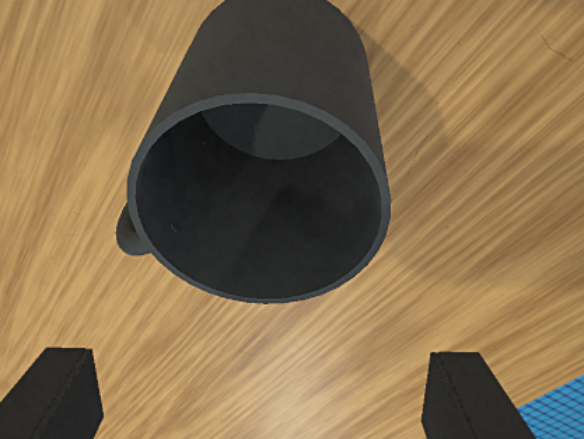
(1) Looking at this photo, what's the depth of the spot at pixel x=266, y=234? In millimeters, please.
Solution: 230 millimeters
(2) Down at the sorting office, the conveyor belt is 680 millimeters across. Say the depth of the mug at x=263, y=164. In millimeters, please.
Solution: 273 millimeters
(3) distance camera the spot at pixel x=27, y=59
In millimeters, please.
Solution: 252 millimeters
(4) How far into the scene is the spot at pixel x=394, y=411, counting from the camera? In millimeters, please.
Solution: 440 millimeters
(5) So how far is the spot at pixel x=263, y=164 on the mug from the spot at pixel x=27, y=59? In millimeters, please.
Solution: 128 millimeters
